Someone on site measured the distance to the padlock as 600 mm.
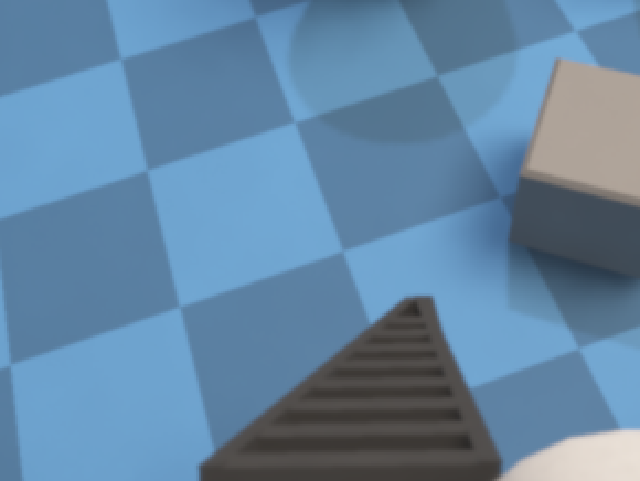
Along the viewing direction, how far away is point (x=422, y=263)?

209 mm

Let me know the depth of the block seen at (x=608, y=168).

175 mm

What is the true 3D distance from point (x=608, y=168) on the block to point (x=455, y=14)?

91 mm

